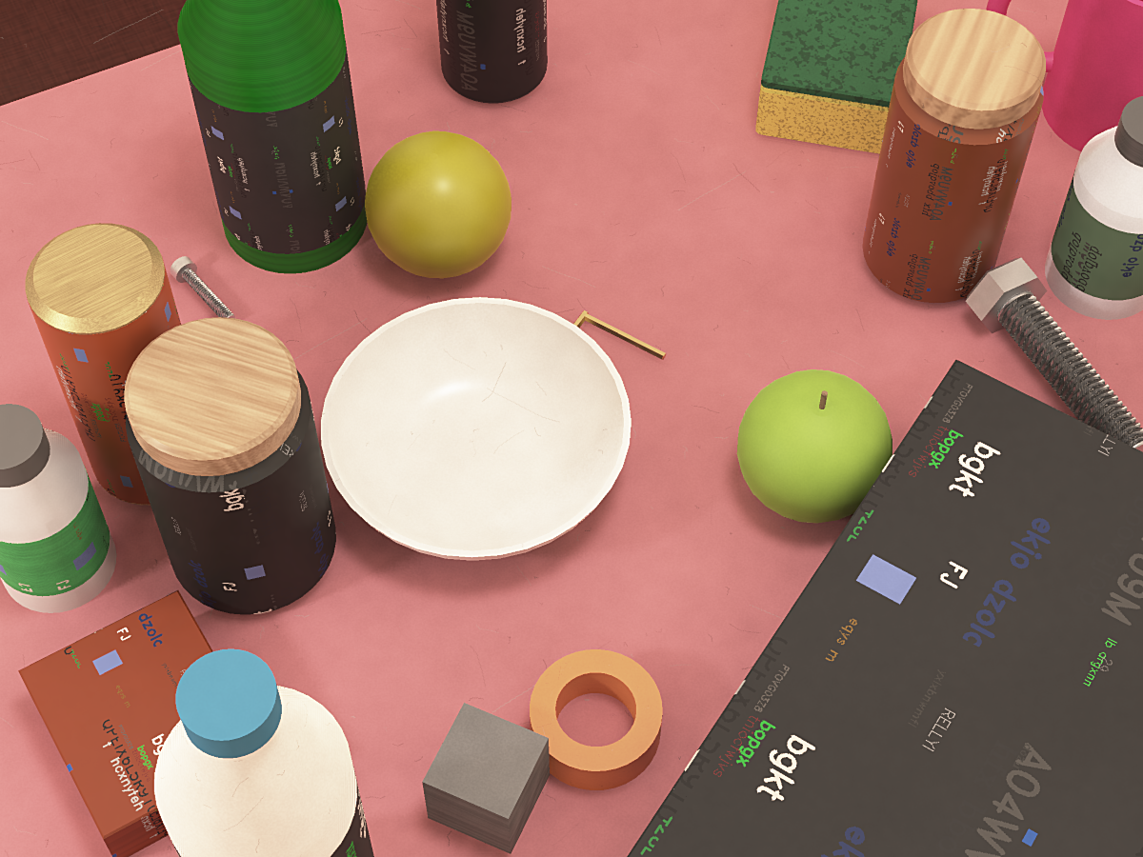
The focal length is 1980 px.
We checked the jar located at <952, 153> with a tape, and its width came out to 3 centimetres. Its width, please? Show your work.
Actual span ≈ 3.0 cm (given)
There's nothing to calculate: the width is 3.0 cm.
